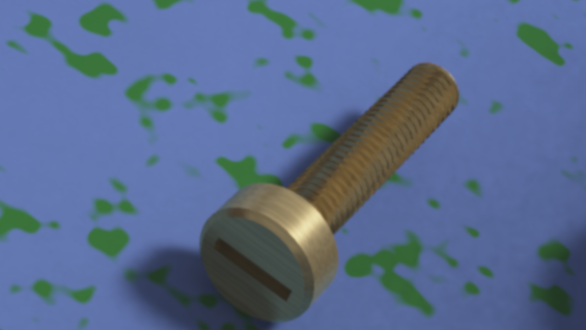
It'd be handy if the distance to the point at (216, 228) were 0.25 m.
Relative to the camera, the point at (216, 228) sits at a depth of 0.23 m.
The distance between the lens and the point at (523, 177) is 0.26 m.
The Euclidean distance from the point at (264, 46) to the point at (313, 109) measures 0.01 m.
